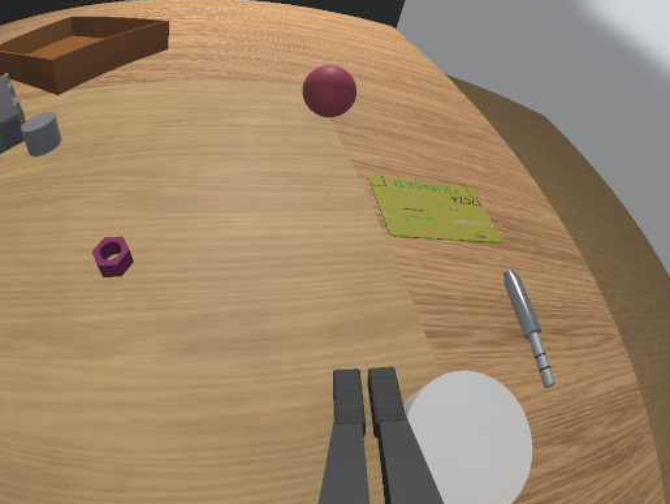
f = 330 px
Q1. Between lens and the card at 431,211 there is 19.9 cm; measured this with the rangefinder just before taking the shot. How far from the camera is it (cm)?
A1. 19.9

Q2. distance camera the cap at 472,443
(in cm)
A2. 9.6

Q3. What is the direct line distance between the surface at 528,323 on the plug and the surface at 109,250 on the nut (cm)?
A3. 20.5

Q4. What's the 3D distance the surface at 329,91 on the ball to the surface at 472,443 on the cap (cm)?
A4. 22.6

